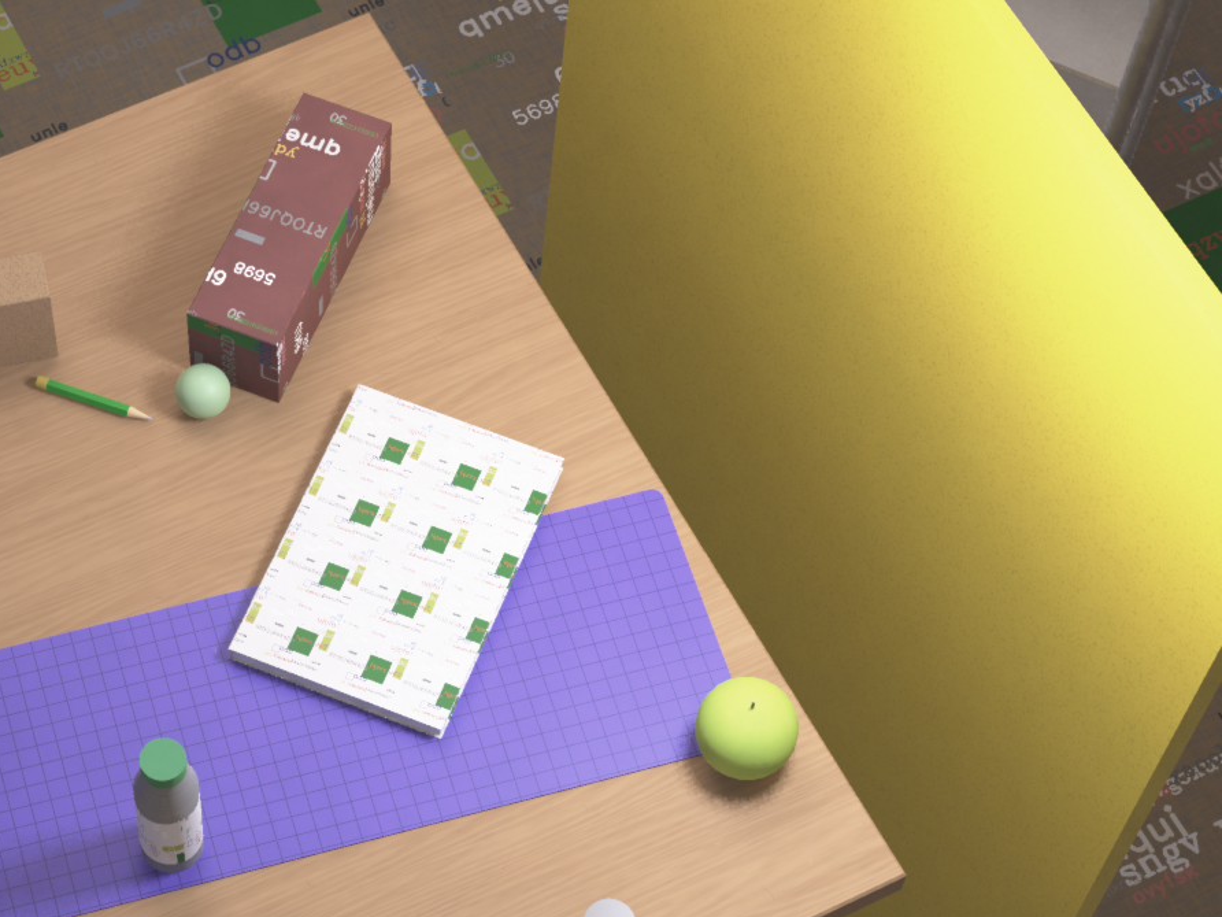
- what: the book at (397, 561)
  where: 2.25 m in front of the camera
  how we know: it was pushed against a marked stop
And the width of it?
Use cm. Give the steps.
Distance = 225.0 cm (given)
Opposite edges: (296, 512), (501, 605)
Size in pixels = sqrt((501 - 296)**2 + (605 - 512)**2) = 225 px
Focal length ~ 3220 px
Real size = distance * size in pixels / focal length = 225.0 * 225 / 3220 = 15.7 cm
